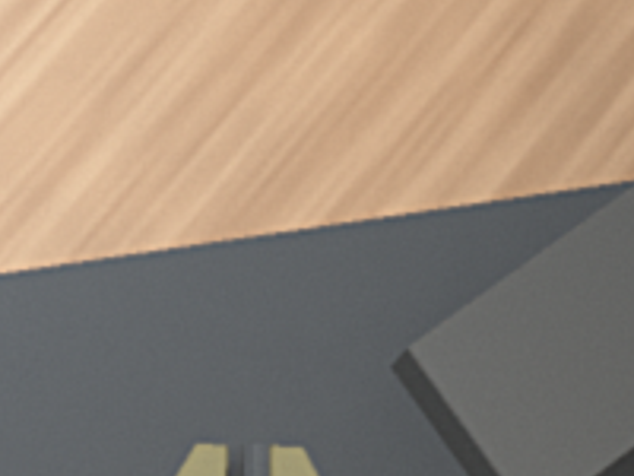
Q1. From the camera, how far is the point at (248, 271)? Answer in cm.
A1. Depth: 37.3 centimetres.

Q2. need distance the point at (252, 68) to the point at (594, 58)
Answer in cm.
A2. Around 7.9 centimetres, point to point.

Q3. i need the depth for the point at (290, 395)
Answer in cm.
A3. About 36.8 centimetres.

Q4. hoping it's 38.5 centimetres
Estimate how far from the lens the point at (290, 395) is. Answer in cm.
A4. Roughly 36.8 centimetres.

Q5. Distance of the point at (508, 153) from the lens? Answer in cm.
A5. 38.2 centimetres.

